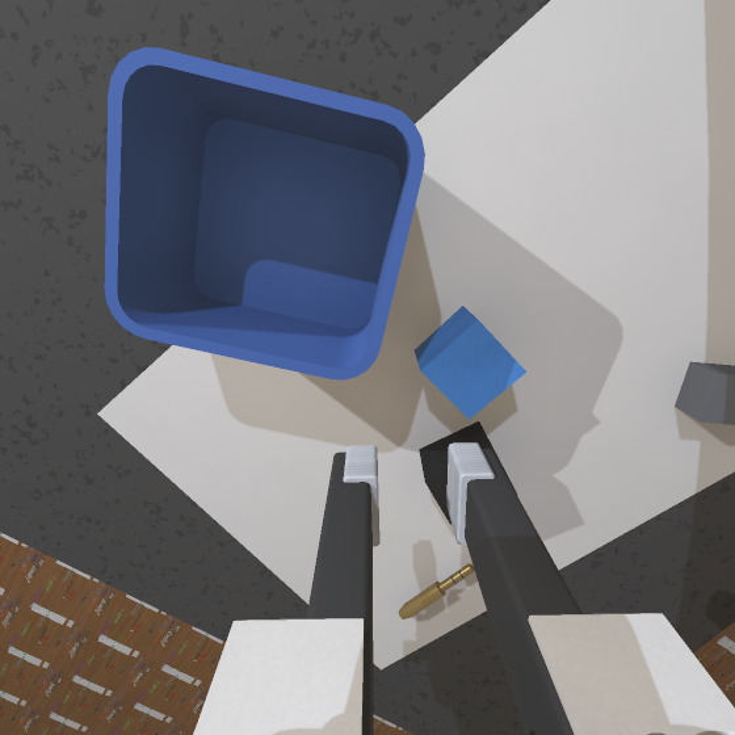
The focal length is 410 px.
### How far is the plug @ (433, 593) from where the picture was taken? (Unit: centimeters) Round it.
31 cm

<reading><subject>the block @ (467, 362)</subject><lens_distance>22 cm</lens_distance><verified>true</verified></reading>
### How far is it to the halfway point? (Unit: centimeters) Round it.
11 cm

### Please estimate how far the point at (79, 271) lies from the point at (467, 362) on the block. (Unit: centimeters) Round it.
24 cm

